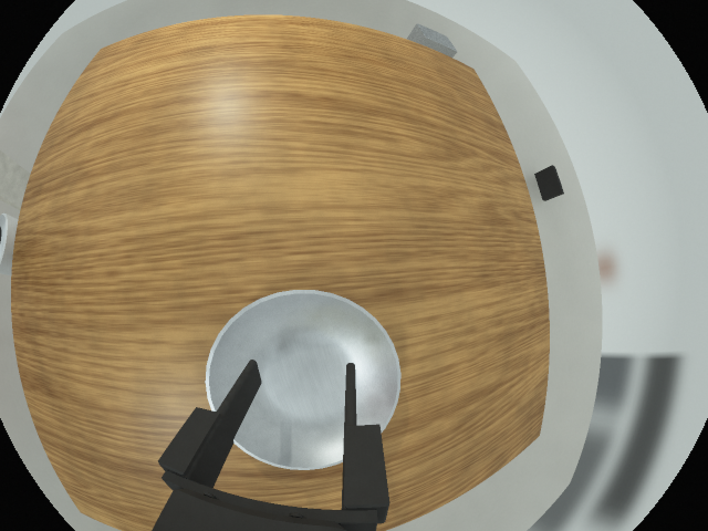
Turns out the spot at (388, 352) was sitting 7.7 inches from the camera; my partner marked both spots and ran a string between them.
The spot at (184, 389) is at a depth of 6.3 inches.
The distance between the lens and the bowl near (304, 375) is 7.7 inches.
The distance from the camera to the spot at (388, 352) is 7.7 inches.
